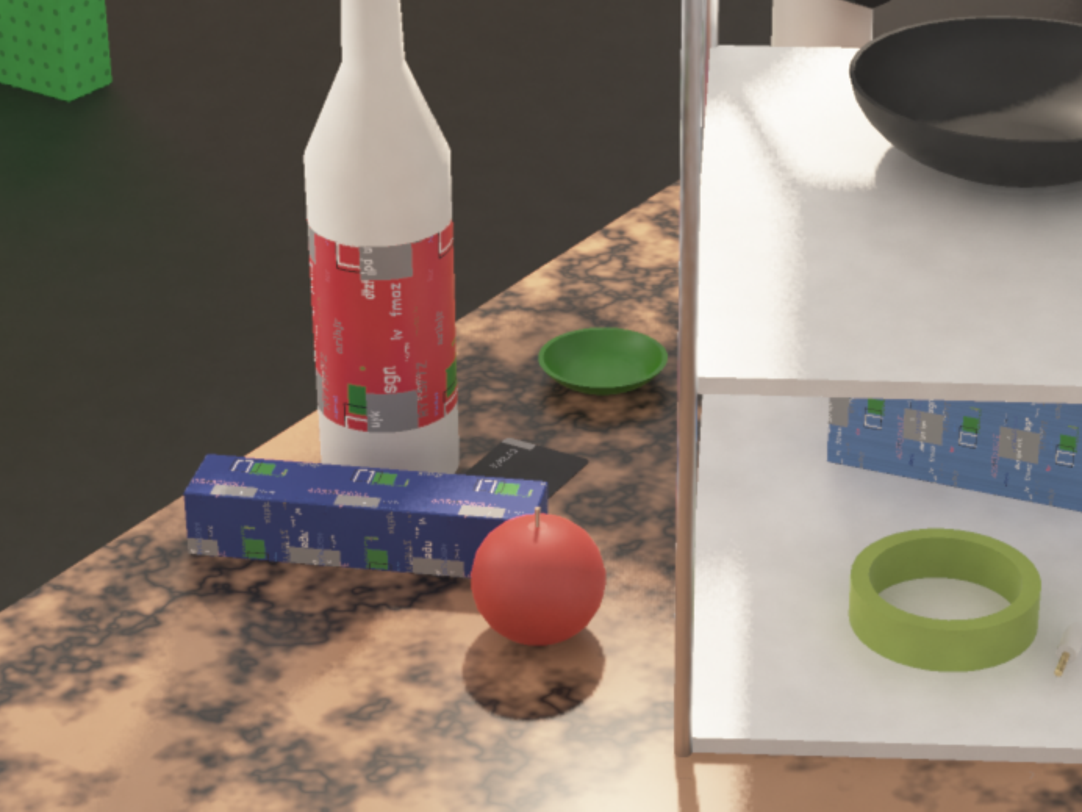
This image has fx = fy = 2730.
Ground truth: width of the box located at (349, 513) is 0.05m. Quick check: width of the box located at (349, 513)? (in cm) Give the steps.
Physical size ≈ 5.0 cm (given)
No estimate is needed, so the answer is 5.0 cm.
